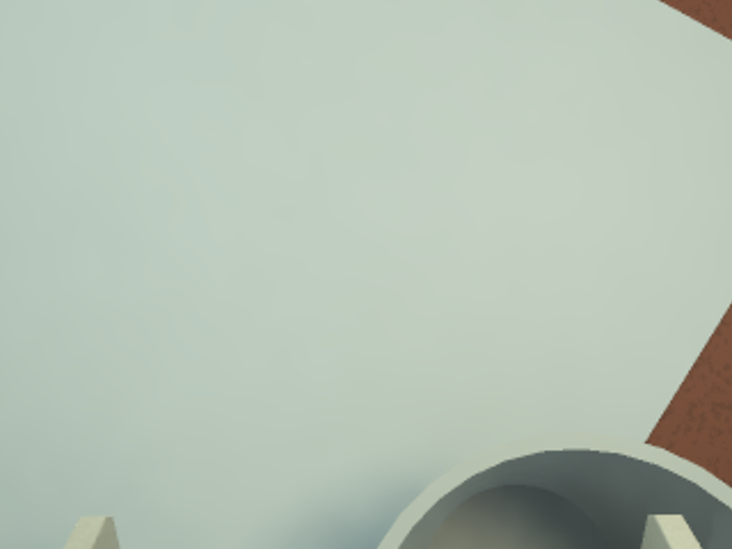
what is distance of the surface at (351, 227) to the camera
The surface at (351, 227) has a depth from the camera of 22.4 centimeters.
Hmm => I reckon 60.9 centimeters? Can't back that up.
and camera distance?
The distance from the camera to the surface at (351, 227) is 22.4 centimeters.
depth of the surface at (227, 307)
Relative to the camera, the surface at (227, 307) sits at a depth of 22.2 centimeters.
